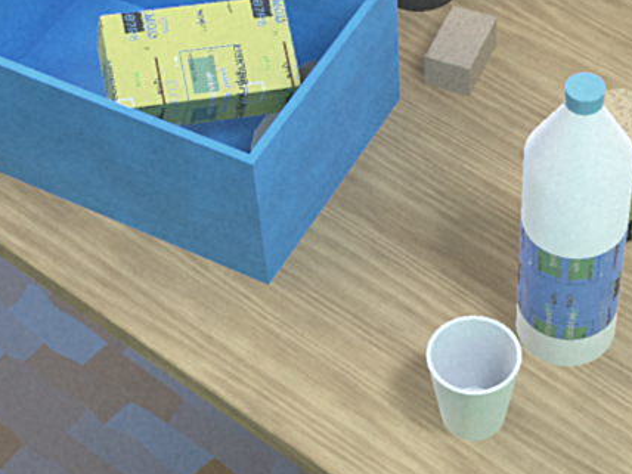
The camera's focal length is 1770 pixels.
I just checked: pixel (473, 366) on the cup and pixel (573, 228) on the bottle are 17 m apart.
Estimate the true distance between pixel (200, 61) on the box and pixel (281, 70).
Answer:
0.08 m
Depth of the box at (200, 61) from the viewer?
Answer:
1.62 m
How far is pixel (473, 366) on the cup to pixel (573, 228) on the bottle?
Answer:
17 m can't be right. It looks like about 0.18 m.
